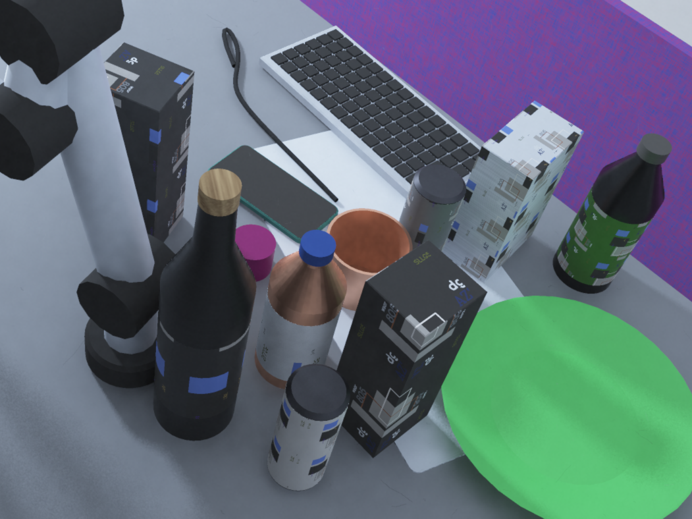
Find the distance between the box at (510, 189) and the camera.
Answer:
96 centimetres
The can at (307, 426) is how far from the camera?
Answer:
77.4 centimetres
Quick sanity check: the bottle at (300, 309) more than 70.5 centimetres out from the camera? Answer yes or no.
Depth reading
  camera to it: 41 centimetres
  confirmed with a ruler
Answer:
no
